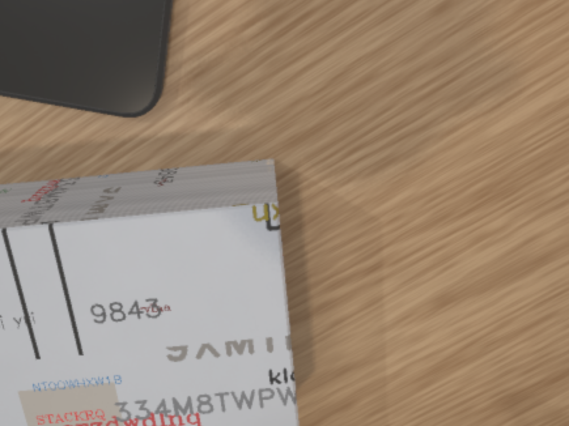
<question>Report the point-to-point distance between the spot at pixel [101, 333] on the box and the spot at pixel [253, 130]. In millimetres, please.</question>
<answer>85 millimetres</answer>
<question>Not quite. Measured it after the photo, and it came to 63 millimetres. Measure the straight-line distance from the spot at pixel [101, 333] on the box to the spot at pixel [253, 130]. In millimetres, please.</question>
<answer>63 millimetres</answer>
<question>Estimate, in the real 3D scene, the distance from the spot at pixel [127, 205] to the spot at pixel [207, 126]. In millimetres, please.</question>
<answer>36 millimetres</answer>
